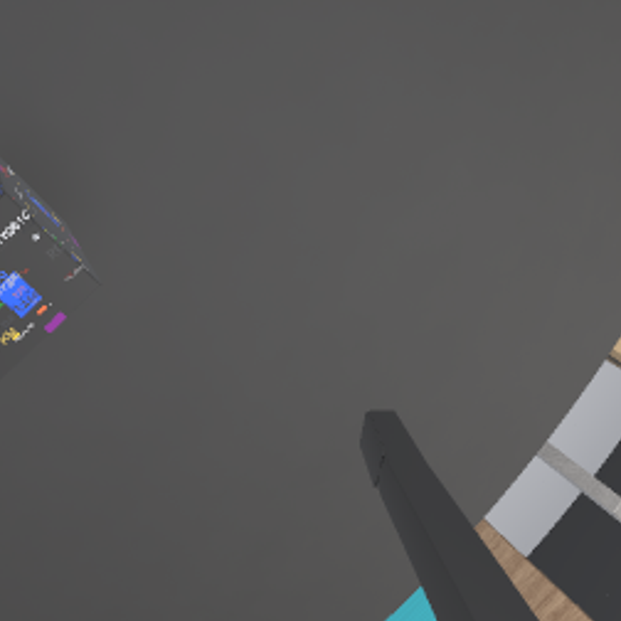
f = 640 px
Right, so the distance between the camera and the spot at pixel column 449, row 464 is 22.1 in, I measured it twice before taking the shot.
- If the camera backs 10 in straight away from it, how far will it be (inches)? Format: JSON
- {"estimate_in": 32.1}
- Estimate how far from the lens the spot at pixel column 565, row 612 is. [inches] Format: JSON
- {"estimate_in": 54.8}
